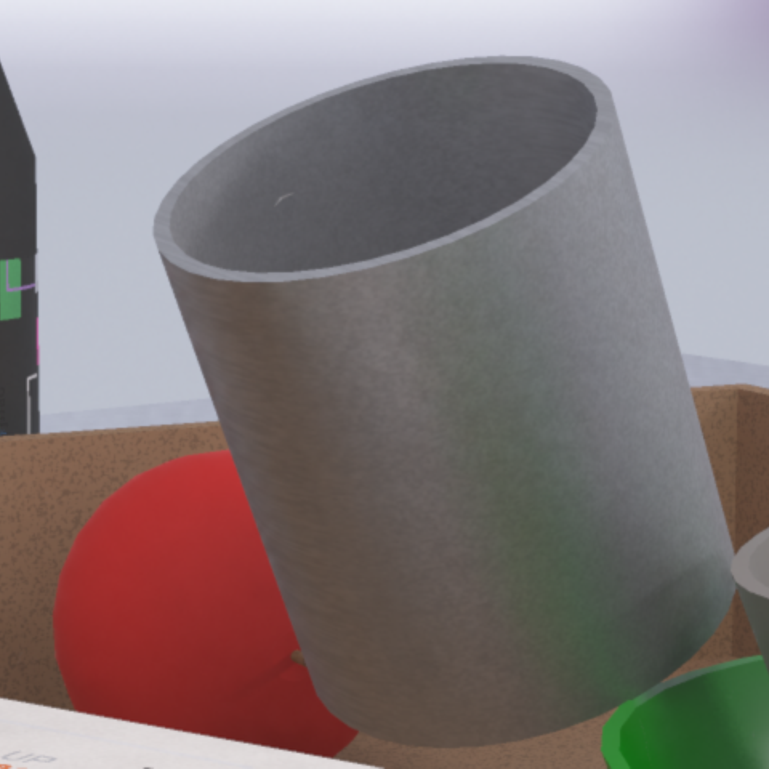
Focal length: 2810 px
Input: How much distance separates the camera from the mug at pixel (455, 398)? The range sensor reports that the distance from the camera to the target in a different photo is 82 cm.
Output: about 45.6 cm
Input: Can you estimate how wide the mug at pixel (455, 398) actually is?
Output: about 7.9 cm
